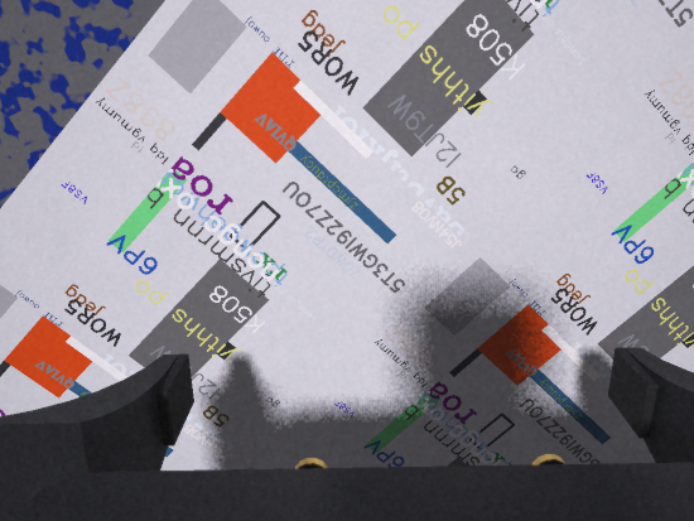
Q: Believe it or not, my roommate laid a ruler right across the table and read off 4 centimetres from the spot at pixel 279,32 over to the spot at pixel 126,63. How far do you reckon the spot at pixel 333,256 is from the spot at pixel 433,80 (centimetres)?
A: 5.6 centimetres.
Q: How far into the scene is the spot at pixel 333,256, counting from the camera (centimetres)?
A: 17.5 centimetres.
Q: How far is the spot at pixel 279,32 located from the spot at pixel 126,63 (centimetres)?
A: 4 centimetres.
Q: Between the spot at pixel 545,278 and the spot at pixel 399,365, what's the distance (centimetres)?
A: 5.2 centimetres.
